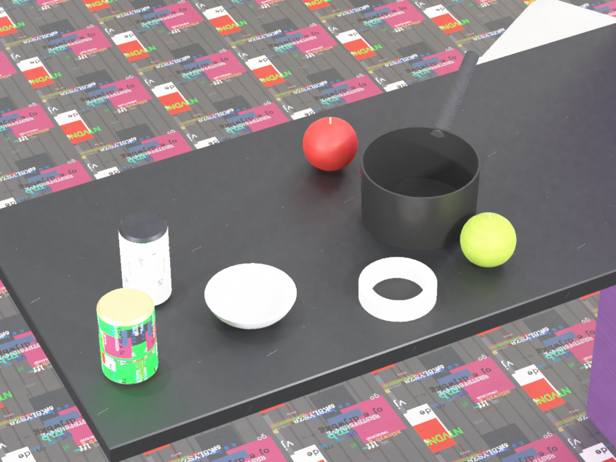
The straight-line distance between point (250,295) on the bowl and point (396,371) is 1.27 m.
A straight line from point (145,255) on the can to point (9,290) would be 0.24 m long.
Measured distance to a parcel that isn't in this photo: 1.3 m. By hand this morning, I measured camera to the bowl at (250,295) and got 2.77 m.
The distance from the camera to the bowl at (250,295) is 2.77 m.
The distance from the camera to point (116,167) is 4.51 m.
